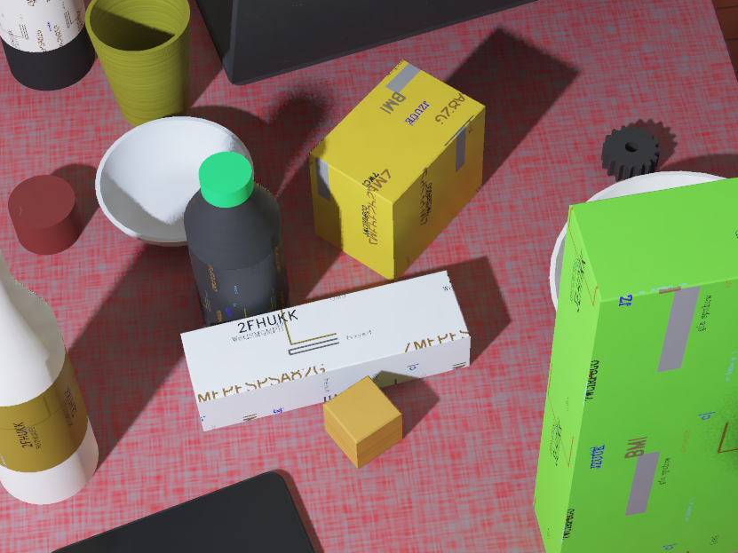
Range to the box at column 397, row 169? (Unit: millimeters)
1019 mm
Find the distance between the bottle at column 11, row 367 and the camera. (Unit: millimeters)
876 mm
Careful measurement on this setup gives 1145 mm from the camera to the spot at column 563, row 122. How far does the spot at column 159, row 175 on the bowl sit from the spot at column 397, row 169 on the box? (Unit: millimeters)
187 mm
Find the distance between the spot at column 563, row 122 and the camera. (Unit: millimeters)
1145 mm
